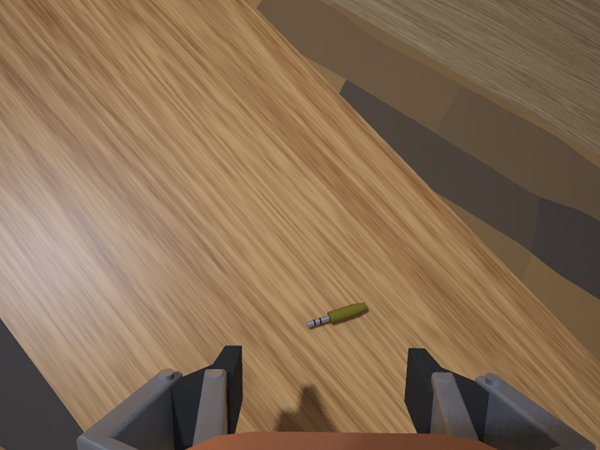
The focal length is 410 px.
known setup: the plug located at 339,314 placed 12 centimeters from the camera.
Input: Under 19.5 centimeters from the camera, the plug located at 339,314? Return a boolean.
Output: True
